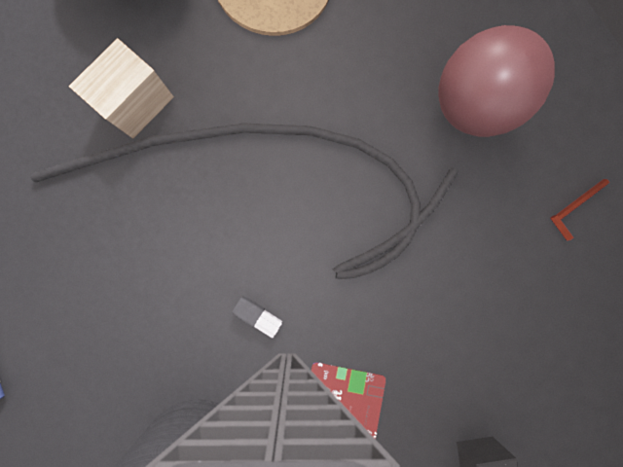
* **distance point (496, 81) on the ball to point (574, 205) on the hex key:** 12.6 centimeters
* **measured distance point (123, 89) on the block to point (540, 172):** 30.3 centimeters
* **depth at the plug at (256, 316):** 22 centimeters
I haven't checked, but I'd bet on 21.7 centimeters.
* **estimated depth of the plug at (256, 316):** 22 centimeters
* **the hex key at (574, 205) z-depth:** 24.6 centimeters
